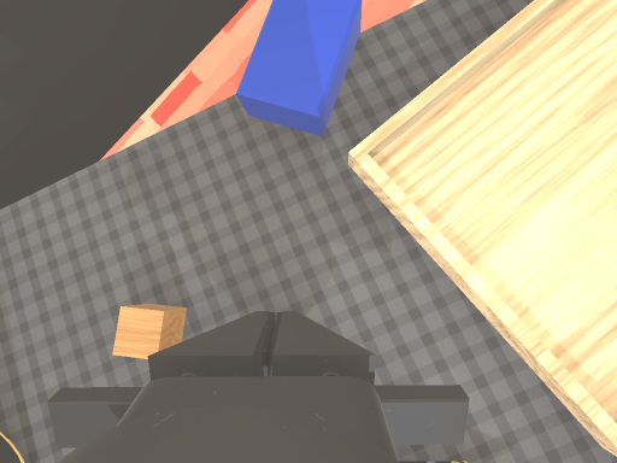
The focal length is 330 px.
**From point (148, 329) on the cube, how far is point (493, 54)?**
6.7in.

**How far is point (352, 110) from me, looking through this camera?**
5.7in.

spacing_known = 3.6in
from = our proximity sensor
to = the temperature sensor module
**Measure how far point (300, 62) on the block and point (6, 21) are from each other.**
17.5in.

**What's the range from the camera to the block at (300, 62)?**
5in.

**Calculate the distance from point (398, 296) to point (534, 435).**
2.6in.

